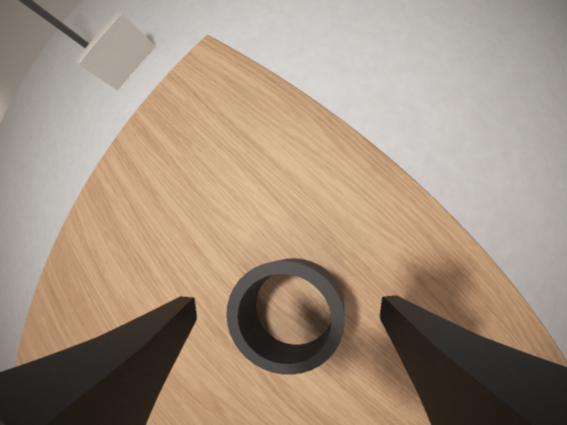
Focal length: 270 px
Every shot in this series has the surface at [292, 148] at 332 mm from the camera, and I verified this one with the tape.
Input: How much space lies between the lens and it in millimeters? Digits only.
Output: 332
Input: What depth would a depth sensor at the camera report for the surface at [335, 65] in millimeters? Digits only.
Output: 1425
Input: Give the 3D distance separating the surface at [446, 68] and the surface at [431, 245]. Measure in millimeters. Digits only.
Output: 1588
